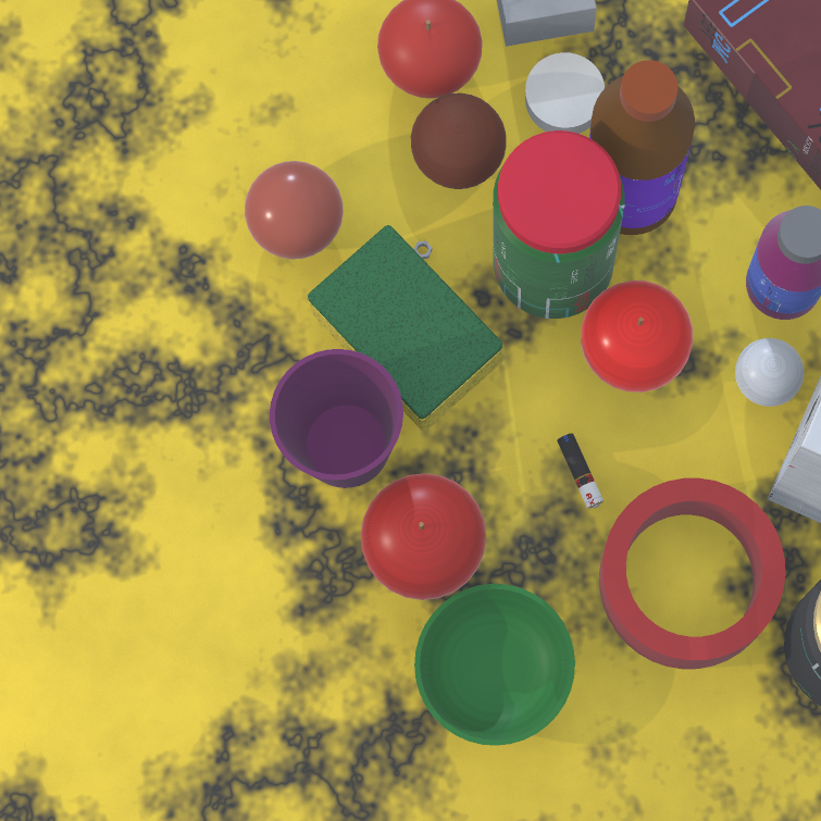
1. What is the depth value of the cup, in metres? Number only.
1.38
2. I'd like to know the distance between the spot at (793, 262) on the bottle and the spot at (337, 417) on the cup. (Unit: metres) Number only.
0.28
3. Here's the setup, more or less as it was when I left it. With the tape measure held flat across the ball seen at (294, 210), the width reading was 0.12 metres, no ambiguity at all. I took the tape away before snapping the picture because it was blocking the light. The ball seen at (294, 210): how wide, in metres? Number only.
0.12
